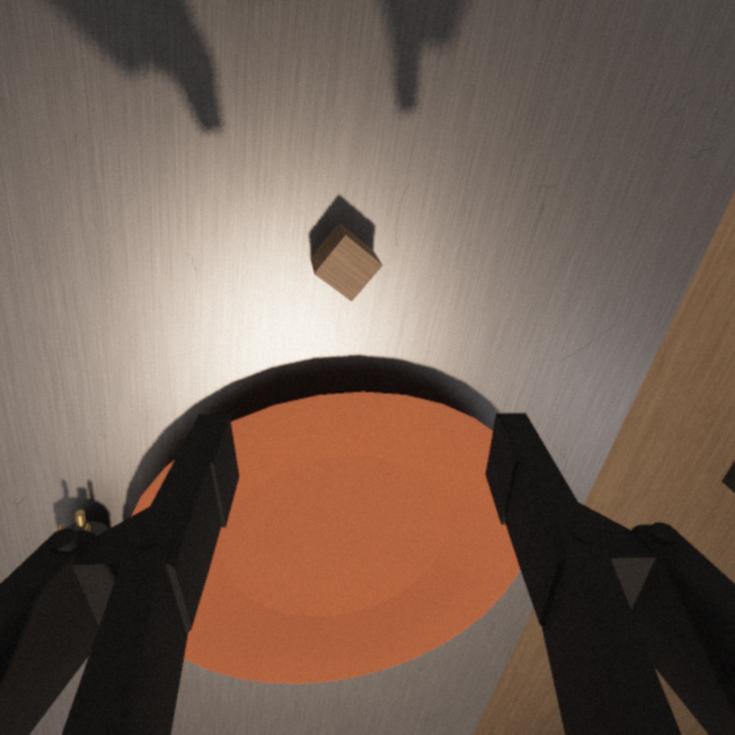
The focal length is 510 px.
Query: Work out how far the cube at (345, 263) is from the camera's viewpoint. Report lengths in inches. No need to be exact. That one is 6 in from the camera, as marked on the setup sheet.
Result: 6
